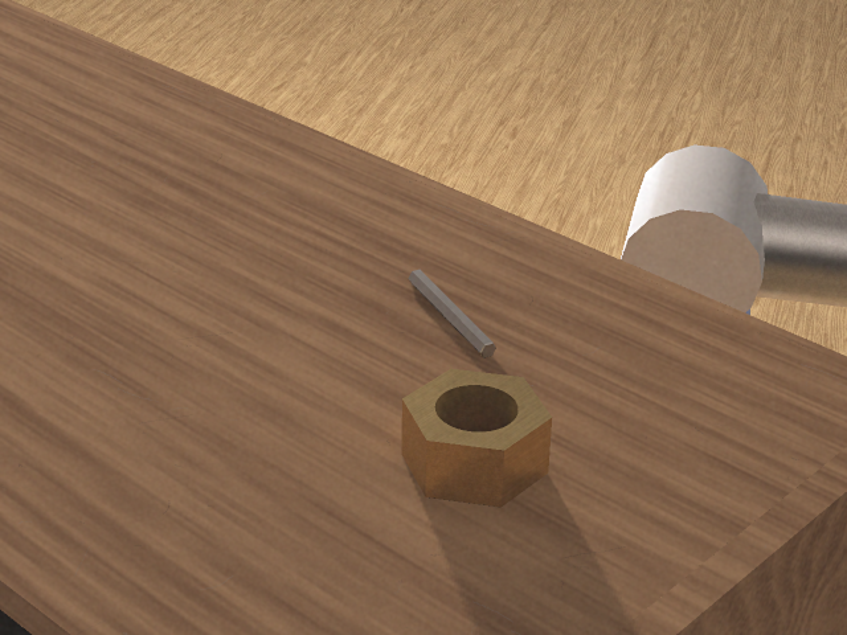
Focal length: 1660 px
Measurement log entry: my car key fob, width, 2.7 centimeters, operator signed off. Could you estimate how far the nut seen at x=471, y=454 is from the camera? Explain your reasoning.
True span ≈ 3.6 cm
Opposite edges: (403, 432), (549, 443)
Apparent span = √((549 - 403)² + (443 - 432)²) = 146 px
Distance from the camera = focal length × true span / apparent span = 1660 × 3.6 / 146 = 40.9 cm
